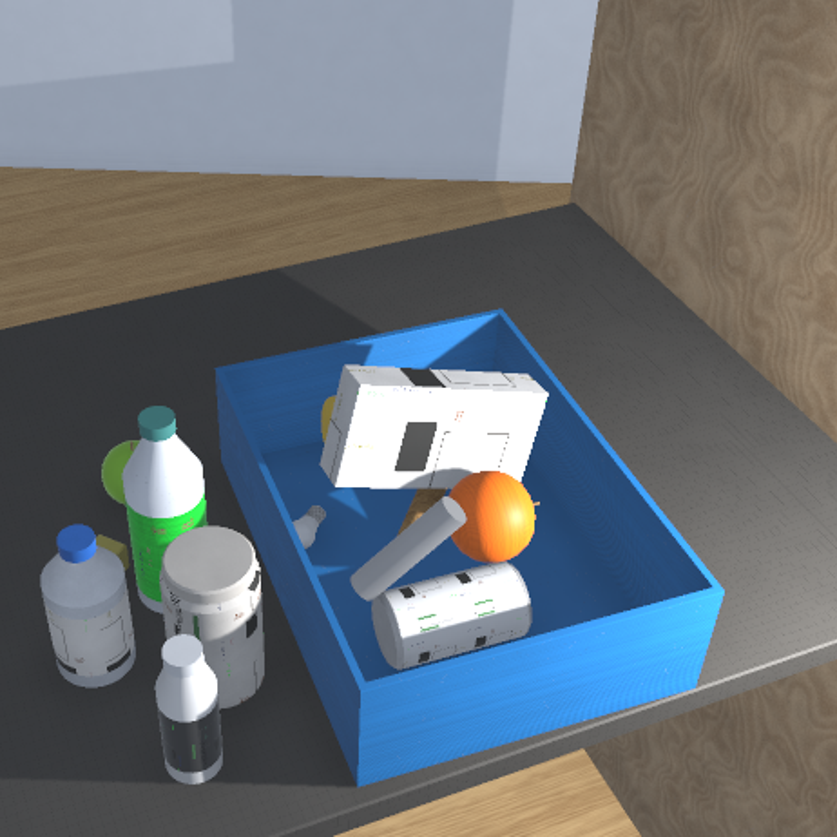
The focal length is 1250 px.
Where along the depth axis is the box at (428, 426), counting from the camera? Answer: approx. 42 inches
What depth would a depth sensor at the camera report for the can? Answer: approx. 40.6 inches
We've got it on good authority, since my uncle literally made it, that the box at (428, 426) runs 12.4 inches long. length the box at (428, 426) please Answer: 12.4 inches
